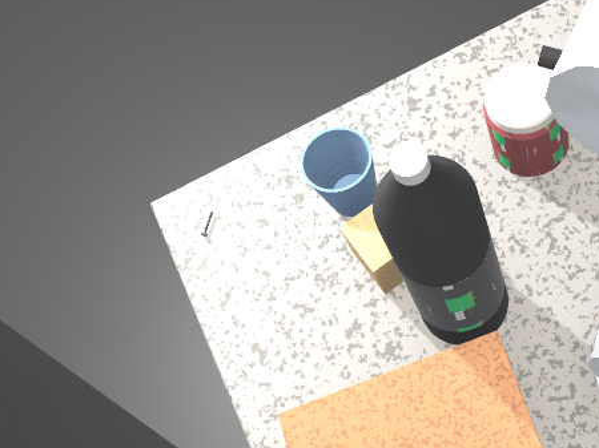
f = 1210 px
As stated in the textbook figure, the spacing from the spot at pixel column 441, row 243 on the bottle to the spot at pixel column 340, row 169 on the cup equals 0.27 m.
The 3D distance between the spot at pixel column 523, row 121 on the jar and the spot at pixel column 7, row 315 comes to 1.27 m.
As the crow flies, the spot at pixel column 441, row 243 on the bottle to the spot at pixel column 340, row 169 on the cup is 0.27 m.
